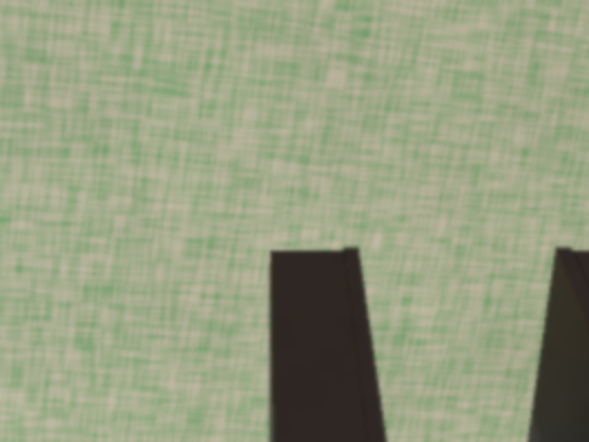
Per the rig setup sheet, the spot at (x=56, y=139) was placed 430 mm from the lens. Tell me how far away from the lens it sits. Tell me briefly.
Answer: The spot at (x=56, y=139) sits 430 mm from the camera.
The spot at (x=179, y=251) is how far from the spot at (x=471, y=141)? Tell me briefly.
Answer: The spot at (x=471, y=141) and the spot at (x=179, y=251) are 124 mm apart.
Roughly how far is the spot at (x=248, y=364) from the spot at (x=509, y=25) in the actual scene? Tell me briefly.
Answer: Straight-line distance, the spot at (x=248, y=364) to the spot at (x=509, y=25): 171 mm.
